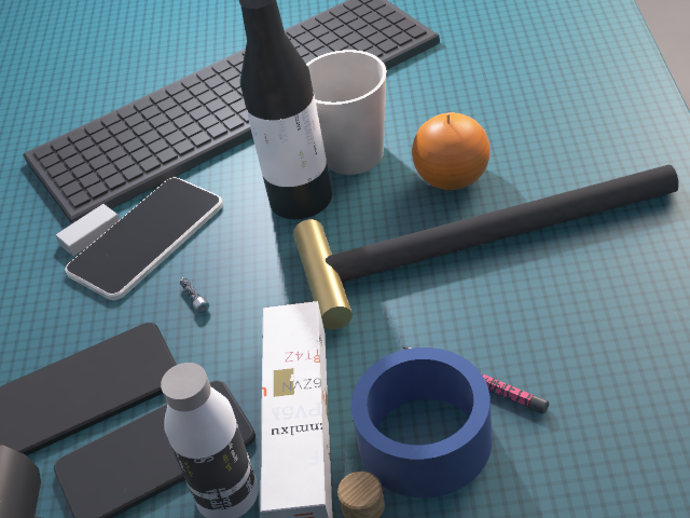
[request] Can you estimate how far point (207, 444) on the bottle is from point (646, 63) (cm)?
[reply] Looks like 63.2cm.
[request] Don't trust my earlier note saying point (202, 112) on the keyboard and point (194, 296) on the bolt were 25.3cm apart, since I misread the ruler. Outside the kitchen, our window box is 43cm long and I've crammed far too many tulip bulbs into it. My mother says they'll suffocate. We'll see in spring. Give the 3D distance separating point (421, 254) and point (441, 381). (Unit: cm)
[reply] Roughly 14.5cm.
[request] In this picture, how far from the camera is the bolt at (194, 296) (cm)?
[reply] It's roughly 91.2cm from the lens.
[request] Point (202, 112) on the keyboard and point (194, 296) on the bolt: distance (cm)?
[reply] Roughly 25.2cm.
